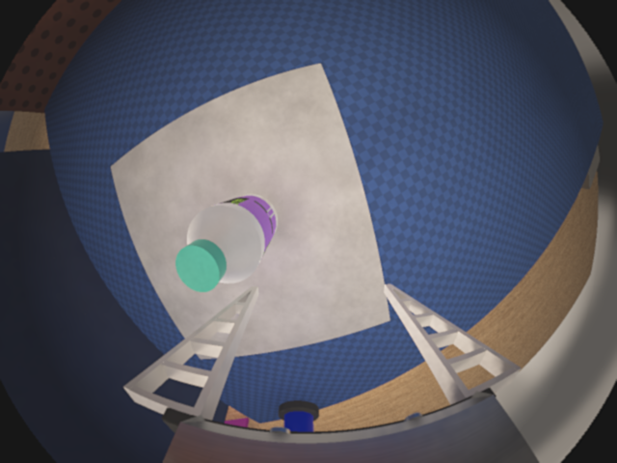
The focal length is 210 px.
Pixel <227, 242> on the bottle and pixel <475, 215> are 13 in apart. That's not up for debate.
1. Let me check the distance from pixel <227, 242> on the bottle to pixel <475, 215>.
13 in
